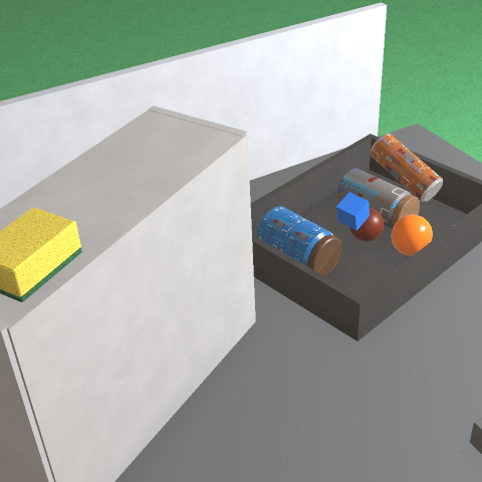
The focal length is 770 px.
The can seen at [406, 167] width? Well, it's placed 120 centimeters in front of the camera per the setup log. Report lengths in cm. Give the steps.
Distance ≈ 120.0 cm (your figure)
Edge pixels: (396, 178), (416, 156)
Apparent size = √((416 − 396)² + (178 − 156)²) = 30 px
Actual size = distance × apparent size ÷ focal length = 120.0 × 30 ÷ 770 = 4.7 cm
